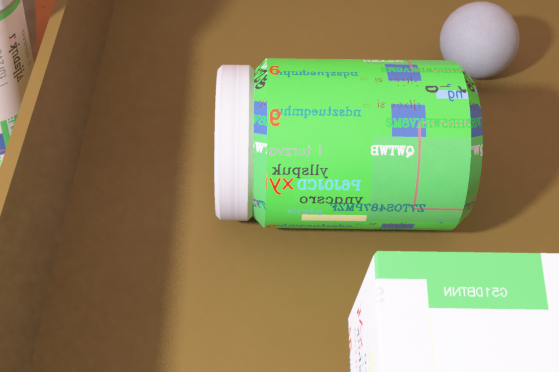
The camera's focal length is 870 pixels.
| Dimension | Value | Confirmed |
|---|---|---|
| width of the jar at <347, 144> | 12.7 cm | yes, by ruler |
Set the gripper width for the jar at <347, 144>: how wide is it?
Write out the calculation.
Physical size = 12.7 cm (as stated)
No estimate is needed, so the answer is 12.7 cm.
